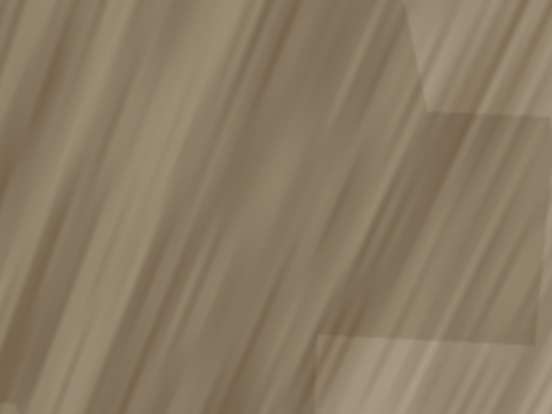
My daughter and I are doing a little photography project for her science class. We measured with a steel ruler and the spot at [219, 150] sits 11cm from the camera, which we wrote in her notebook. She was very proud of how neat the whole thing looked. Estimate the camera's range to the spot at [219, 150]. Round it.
11cm
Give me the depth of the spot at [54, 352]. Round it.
11cm
